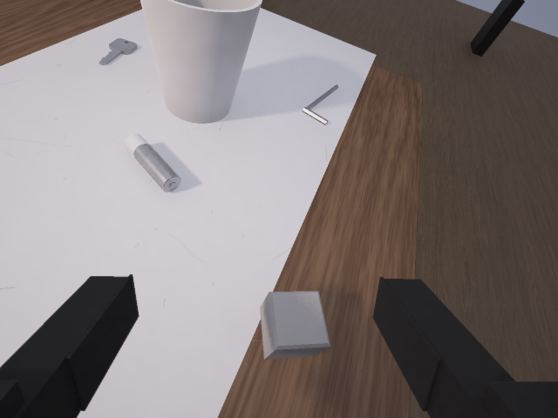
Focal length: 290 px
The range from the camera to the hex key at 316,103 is 0.3 m.
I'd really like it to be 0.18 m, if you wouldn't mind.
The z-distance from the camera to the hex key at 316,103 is 0.3 m.
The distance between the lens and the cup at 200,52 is 0.19 m.
